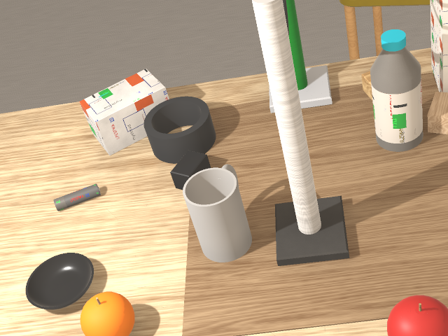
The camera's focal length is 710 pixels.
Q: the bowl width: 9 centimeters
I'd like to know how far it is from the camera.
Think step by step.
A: Physical size ≈ 9.0 cm (from the question)
Endpoints: (27, 298), (92, 265)
Size in the image = √((92 - 27)² + (298 - 265)²) = 73 px
Distance = focal length · physical size / size in the image = 710 · 9.0 / 73 = 87.5 cm
